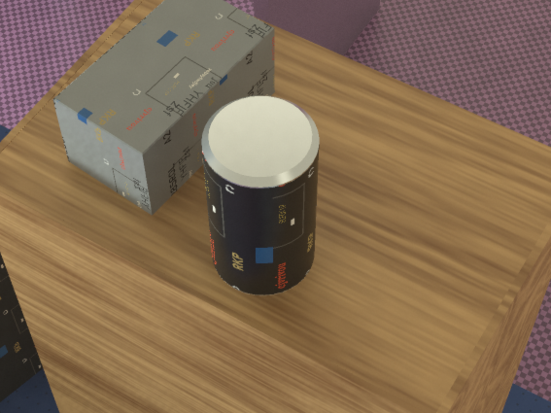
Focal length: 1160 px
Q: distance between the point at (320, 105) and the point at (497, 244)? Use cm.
16.3
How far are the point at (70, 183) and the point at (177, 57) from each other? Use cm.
11.3
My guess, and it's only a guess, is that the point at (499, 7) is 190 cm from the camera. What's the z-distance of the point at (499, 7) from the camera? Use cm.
293.9
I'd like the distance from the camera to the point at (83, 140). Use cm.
75.2
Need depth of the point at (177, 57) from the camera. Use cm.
75.7
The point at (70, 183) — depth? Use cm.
78
